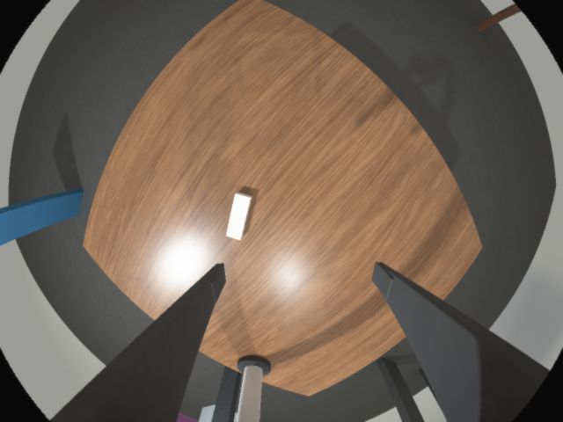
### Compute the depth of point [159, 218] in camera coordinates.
31.7 centimetres

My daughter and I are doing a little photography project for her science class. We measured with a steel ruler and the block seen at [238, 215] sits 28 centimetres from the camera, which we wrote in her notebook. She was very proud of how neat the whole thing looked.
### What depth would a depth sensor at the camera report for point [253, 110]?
26.2 centimetres

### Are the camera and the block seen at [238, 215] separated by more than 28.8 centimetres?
No

